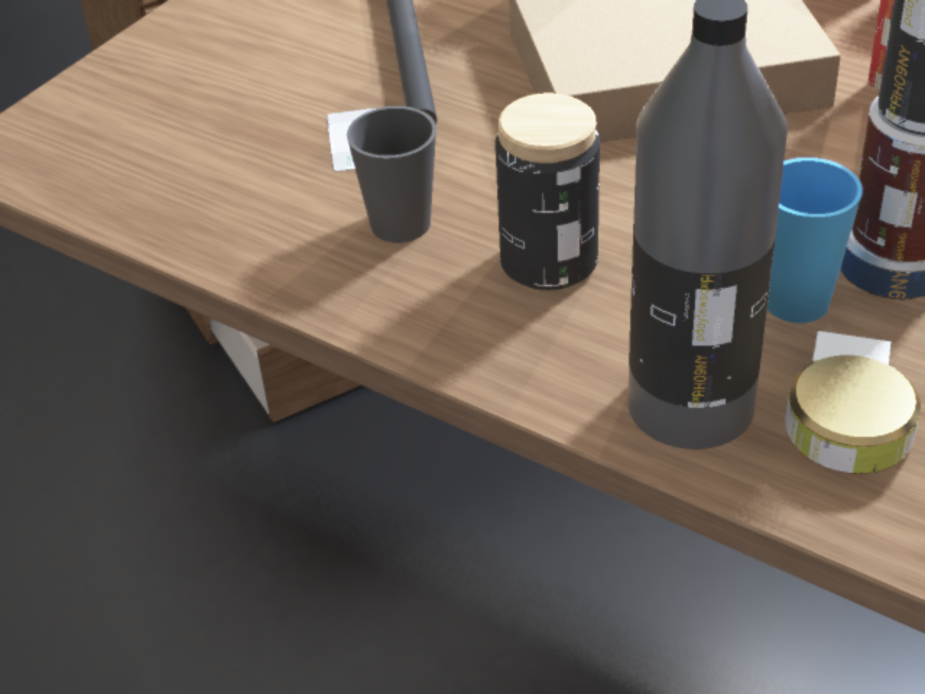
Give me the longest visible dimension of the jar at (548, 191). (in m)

0.145

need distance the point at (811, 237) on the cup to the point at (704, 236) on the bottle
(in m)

0.176

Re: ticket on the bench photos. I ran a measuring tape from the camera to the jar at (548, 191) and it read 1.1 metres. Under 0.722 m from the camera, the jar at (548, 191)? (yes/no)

no

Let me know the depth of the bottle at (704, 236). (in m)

0.912

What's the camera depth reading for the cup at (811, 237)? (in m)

1.064

